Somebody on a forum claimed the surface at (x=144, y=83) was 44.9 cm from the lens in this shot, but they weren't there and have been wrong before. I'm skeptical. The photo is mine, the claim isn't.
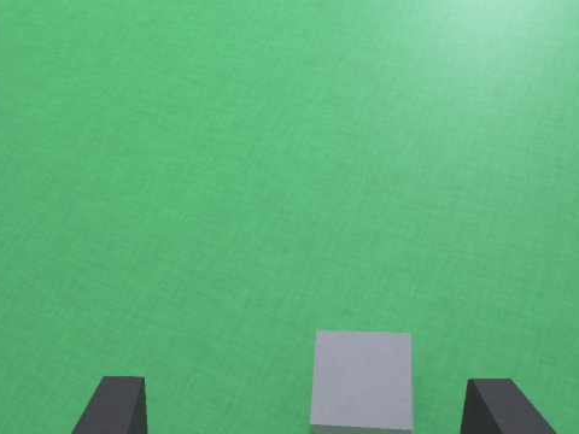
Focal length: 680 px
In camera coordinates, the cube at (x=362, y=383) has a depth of 22.7 cm.
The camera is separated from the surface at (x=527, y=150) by 30.1 cm.
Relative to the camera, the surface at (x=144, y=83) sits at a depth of 36.4 cm.
